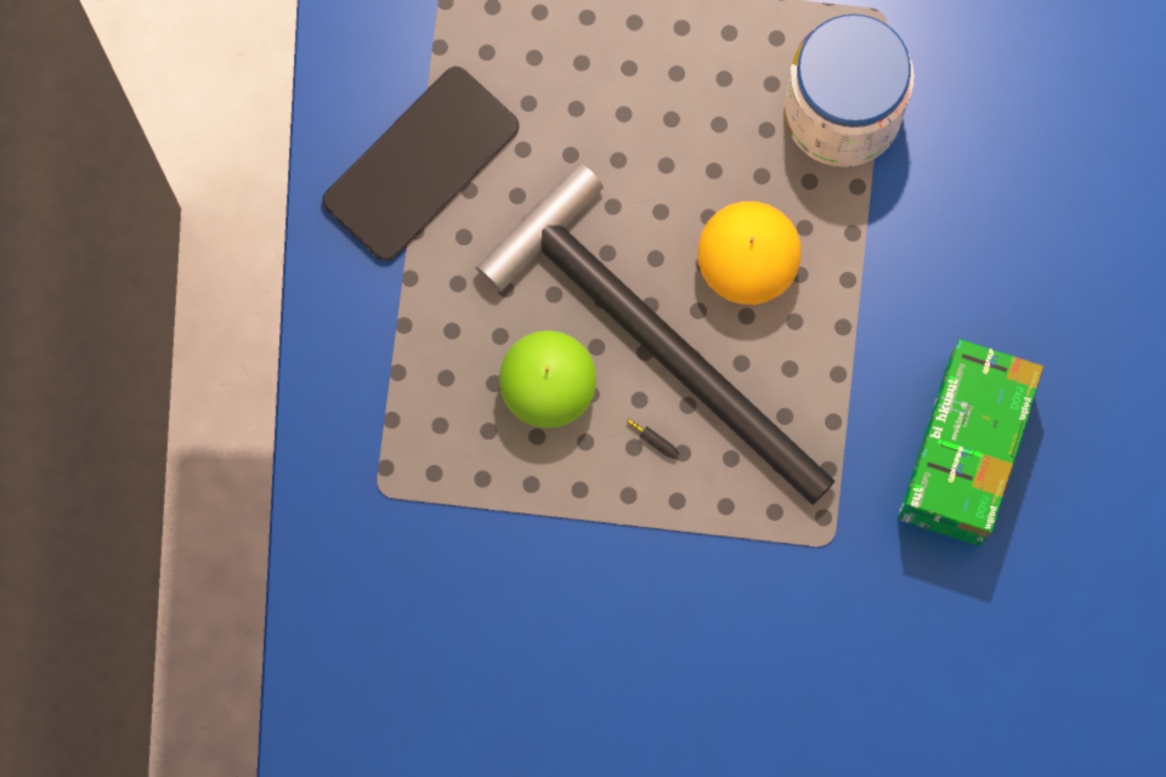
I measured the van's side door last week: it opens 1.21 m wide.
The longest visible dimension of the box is 0.14 m.
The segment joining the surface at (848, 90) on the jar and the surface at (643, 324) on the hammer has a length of 0.23 m.
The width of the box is 0.07 m.
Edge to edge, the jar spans 0.09 m.
